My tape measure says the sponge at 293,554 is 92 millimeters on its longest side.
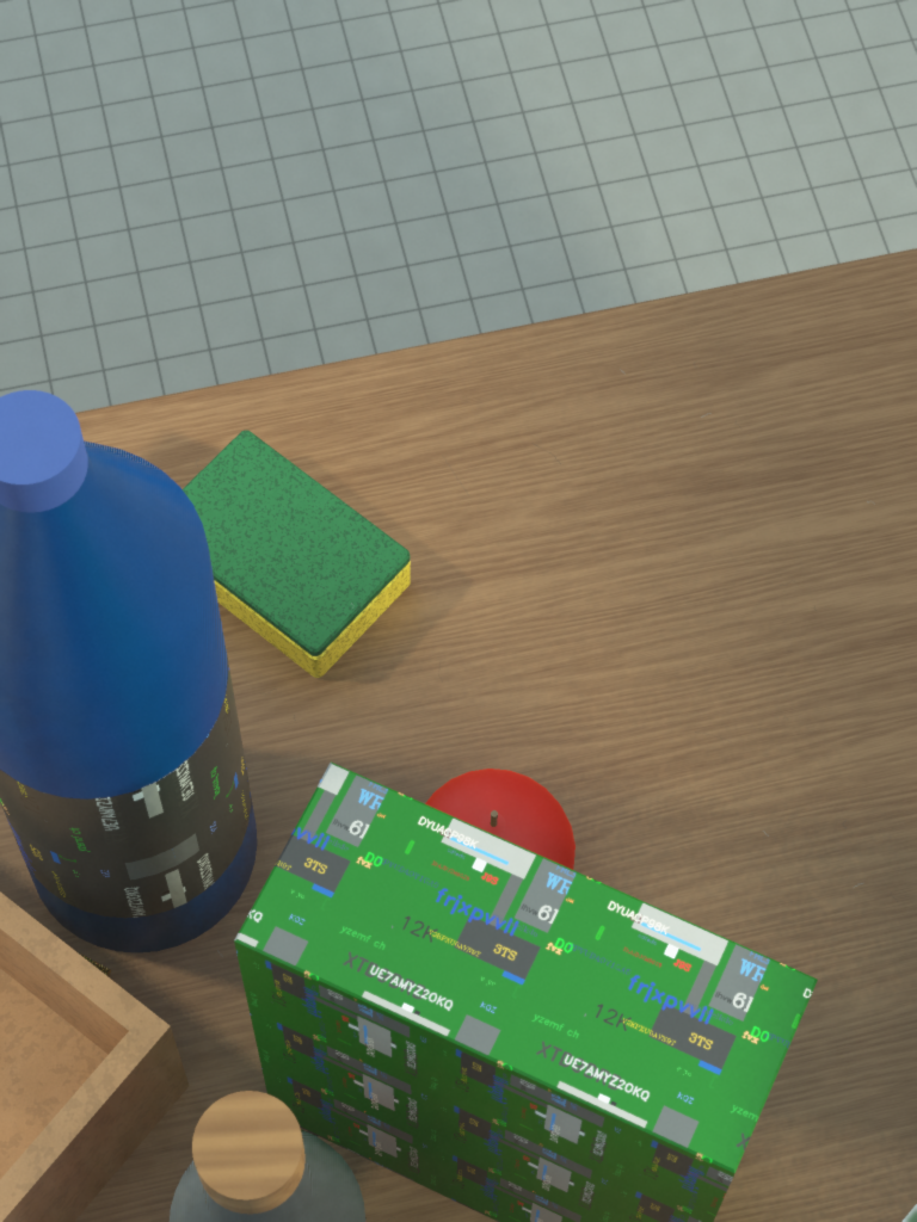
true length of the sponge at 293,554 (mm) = 92
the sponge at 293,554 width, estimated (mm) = 62
